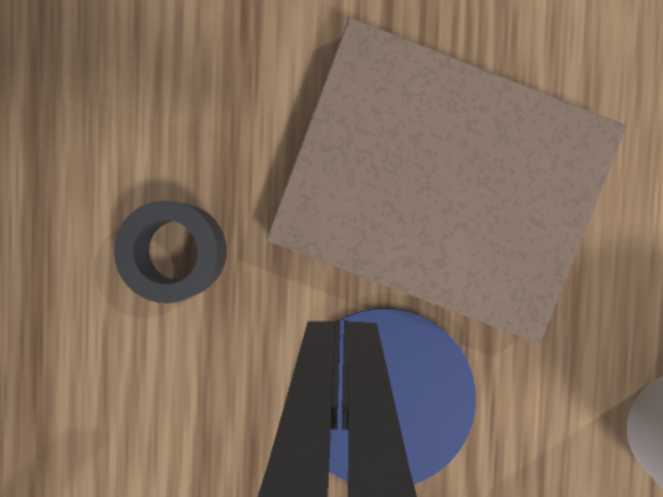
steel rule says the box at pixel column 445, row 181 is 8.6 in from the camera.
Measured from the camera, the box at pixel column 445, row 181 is 8.6 in away.
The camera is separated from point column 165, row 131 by 9.5 in.
